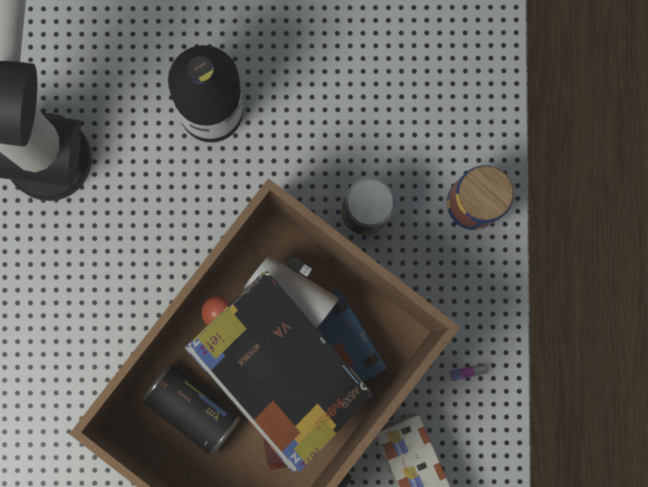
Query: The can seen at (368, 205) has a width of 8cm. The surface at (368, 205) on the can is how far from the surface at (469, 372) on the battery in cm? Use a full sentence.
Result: A string stretched from the surface at (469, 372) on the battery to the surface at (368, 205) on the can would measure 35cm.
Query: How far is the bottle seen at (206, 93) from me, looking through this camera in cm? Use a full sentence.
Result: Seen from the camera, the bottle seen at (206, 93) lies at a depth of 232cm.
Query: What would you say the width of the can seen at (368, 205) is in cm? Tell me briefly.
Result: In reality, the can seen at (368, 205) is 8cm wide.
